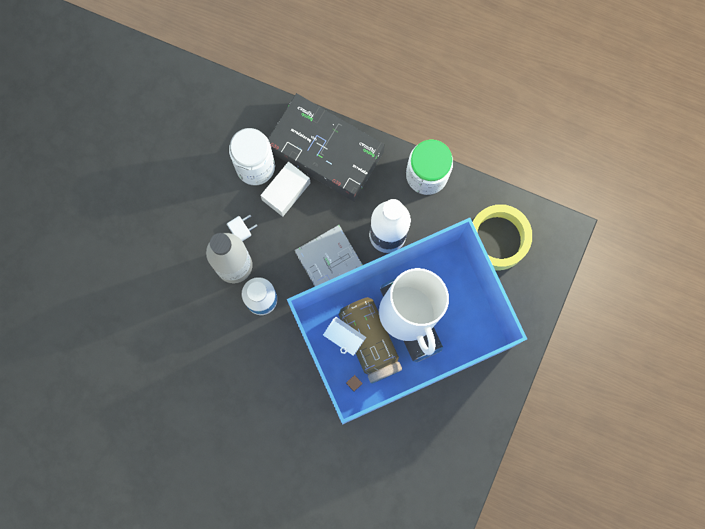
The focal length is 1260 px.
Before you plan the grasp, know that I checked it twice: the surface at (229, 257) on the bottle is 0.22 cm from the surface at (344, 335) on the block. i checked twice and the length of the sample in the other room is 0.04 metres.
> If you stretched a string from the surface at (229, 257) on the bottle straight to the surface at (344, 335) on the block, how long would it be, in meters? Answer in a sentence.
I think there's been a mix-up: it looks like 0.22 metres, not 0.22 cm.
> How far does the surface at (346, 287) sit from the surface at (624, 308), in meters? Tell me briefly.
Somewhere around 1.01 metres.
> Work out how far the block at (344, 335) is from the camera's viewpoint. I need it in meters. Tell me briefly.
Estimated at 1.95 metres.
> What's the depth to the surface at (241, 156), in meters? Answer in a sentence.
It's about 1.93 metres away.
